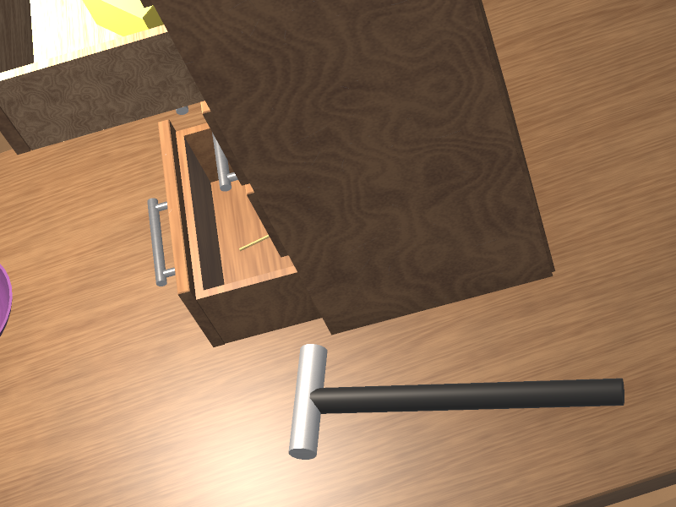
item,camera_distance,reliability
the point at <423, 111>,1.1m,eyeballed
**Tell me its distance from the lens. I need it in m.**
approximately 1.39m

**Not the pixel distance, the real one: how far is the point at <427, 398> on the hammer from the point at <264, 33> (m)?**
approximately 0.44m

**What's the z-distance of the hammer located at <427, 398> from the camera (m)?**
approximately 1.57m

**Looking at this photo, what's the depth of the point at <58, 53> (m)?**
approximately 1.43m

